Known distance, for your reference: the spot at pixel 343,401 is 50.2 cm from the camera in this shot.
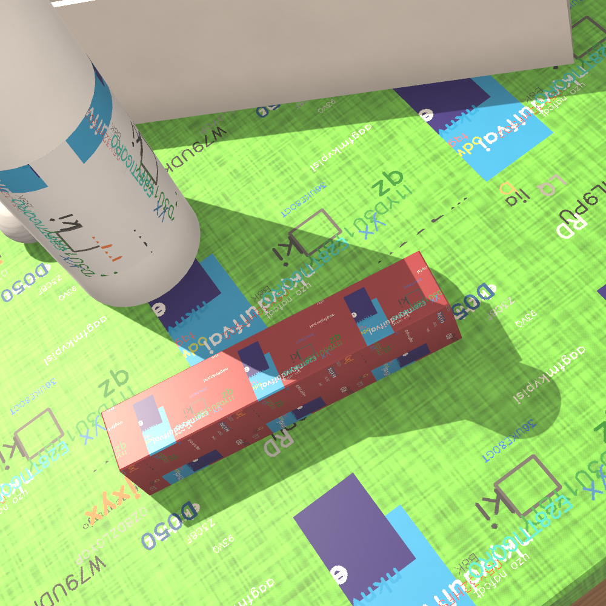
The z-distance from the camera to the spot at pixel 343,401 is 50.2 cm.
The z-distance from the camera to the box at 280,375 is 47.8 cm.
